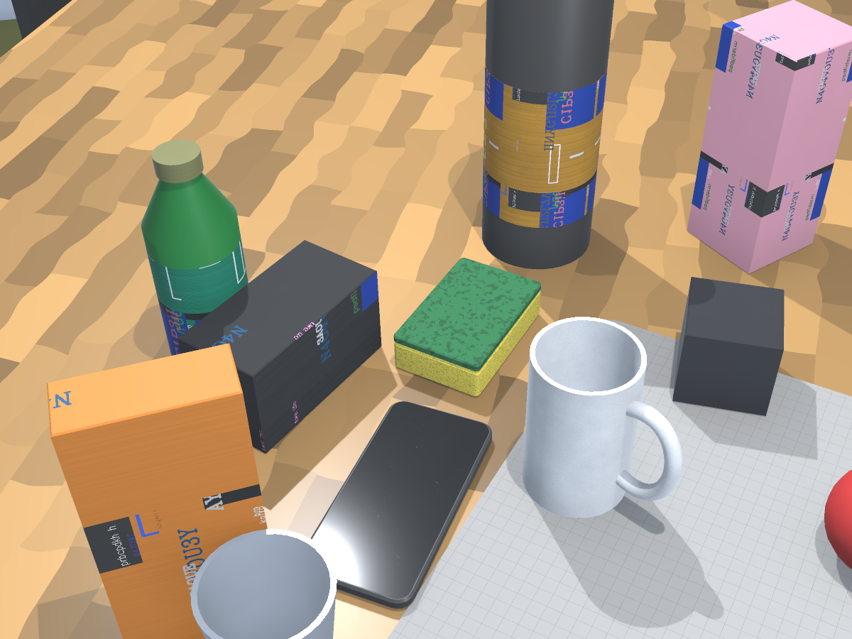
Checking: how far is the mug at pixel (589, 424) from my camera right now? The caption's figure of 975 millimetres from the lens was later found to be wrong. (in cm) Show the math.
True span ≈ 8.2 cm
Edge pixels: (525, 417), (664, 417)
Span in pixels = 664 - 525 = 139 px
Focal length ≈ 1070 px
Depth = focal length * true span / span in pixels = 1070 * 8.2 / 139 = 63.1 cm
